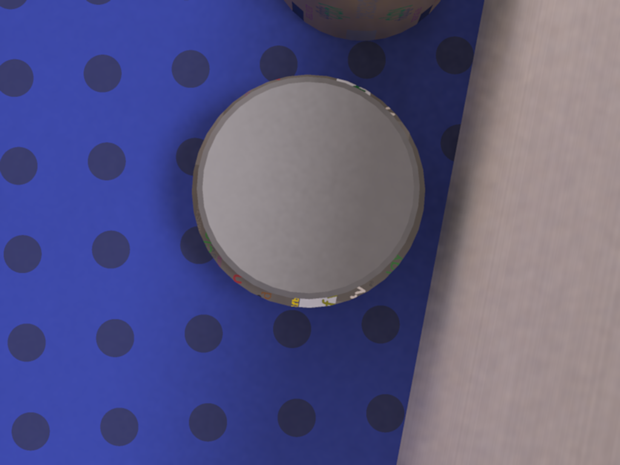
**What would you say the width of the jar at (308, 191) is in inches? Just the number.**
3.1

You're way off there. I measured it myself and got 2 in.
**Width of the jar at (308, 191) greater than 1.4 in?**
yes

